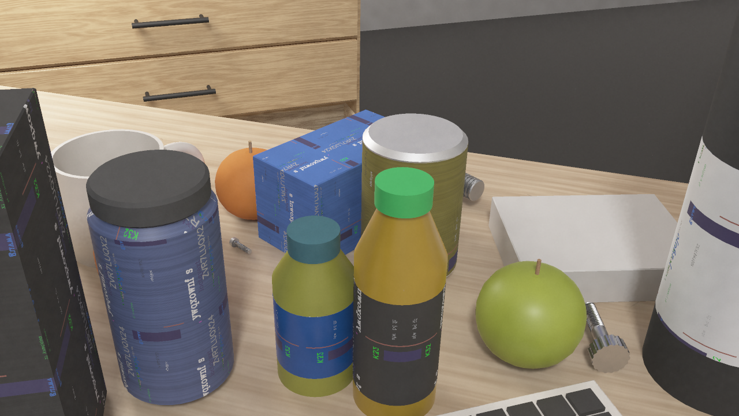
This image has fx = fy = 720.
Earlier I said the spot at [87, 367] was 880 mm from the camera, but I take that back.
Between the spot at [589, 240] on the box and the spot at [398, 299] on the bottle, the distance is 223 mm.
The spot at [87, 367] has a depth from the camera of 387 mm.
